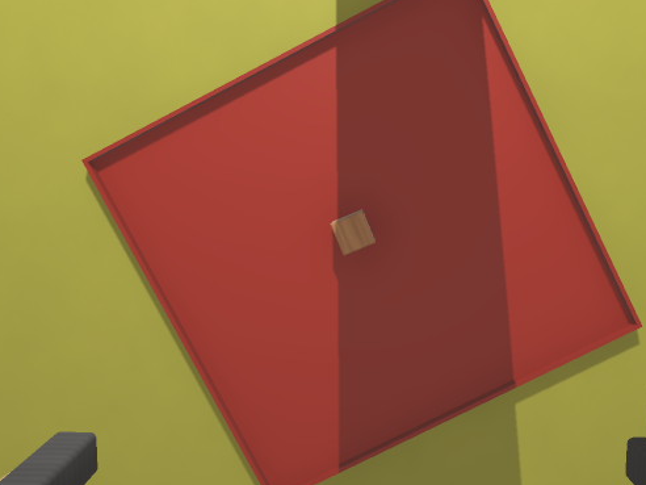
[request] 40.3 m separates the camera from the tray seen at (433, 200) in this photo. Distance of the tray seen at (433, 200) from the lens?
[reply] I think there's been a mix-up: it looks like 40.3 cm, not 40.3 m.
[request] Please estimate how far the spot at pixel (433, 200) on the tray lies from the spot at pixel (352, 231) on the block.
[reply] 6.9 cm
